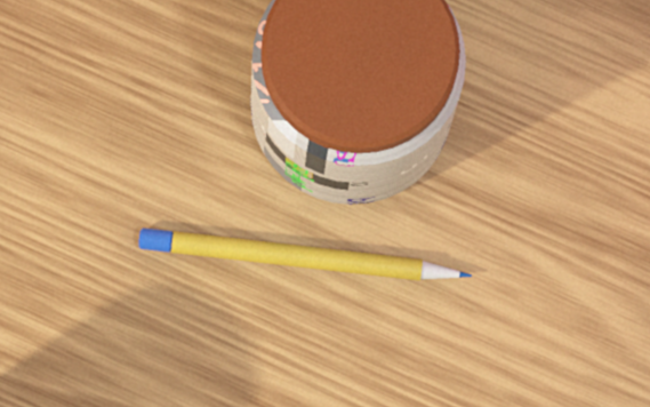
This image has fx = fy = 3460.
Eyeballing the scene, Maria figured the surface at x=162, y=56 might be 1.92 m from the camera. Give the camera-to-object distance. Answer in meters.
Approx. 1.49 m.
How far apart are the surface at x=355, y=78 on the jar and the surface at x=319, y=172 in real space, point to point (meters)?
Approx. 0.06 m.
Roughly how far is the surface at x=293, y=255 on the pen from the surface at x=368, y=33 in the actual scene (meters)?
Approx. 0.13 m.
